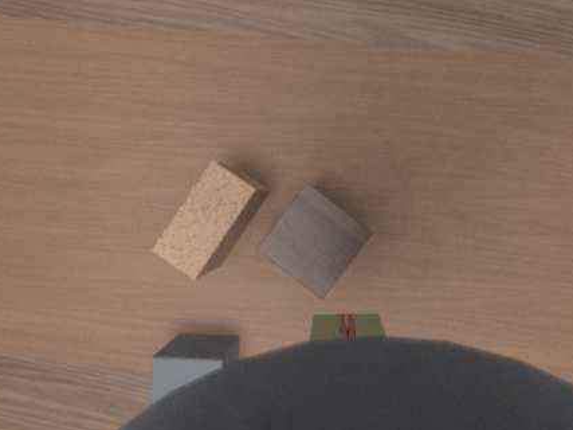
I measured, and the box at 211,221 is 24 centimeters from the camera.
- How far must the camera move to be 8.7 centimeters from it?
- 15.3 centimeters
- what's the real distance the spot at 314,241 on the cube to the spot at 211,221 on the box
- about 6.4 centimeters
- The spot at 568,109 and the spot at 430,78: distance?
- about 10.6 centimeters
